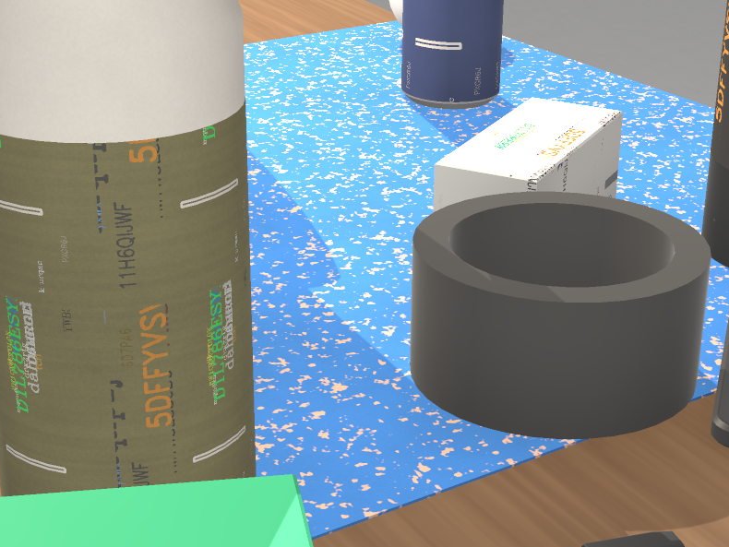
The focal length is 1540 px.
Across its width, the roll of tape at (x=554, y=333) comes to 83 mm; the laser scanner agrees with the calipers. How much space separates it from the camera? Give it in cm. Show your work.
Actual span = 8.3 cm (from the question)
Edges: (410, 311), (703, 319)
Apparent span = sqrt((703 - 410)^2 + (319 - 311)^2) = 293 px
Distance from the camera = focal length * actual span / apparent span = 1540 * 8.3 / 293 = 43.6 cm
